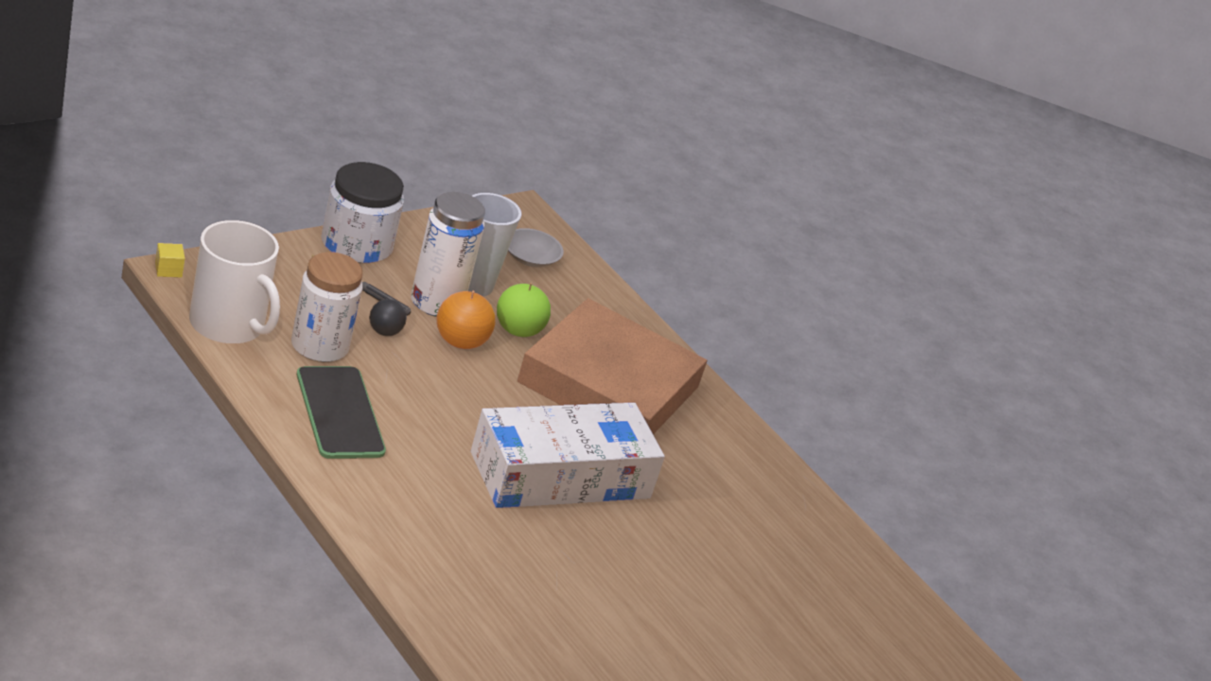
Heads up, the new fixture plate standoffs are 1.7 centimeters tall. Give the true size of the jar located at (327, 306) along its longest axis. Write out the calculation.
Depth ~ 216.7 cm
Endpoints: (316, 361), (338, 252)
Span in pixels = sqrt((338 - 316)**2 + (361 - 252)**2) = 111 px
Focal length ~ 1970 px
True span = depth * span in pixels / focal length = 216.7 * 111 / 1970 = 12.2 cm
